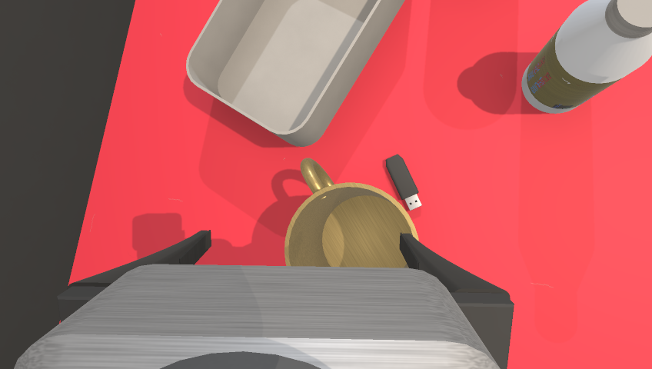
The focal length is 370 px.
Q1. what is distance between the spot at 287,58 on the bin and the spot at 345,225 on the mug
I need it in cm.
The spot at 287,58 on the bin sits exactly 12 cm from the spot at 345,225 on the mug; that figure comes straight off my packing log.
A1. 12

